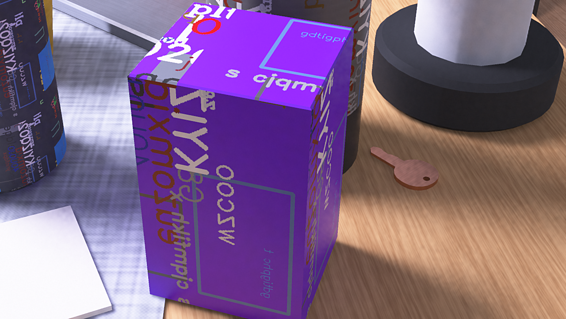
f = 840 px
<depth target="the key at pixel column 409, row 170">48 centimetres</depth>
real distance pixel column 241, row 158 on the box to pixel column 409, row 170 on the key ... 17.2 centimetres
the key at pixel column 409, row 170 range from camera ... 48 centimetres
